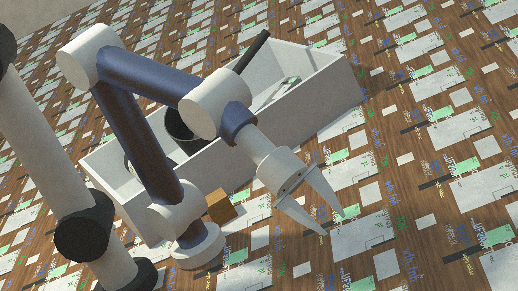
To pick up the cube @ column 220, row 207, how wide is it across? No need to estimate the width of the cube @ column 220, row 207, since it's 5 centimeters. 5 centimeters
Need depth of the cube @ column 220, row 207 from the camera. 164 centimeters
